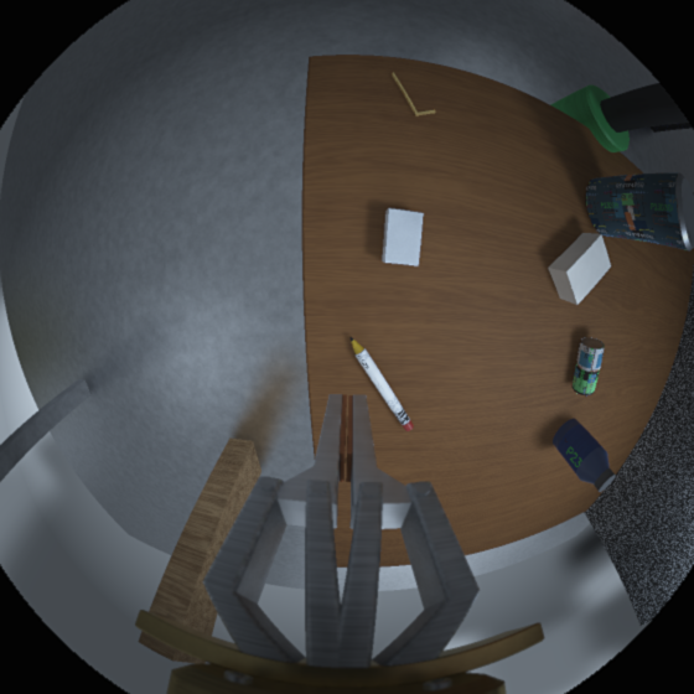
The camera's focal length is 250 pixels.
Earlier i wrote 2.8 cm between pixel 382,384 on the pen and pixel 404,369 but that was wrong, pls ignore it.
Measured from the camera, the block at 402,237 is 16.8 cm away.
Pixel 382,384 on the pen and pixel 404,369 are 2.5 cm apart.
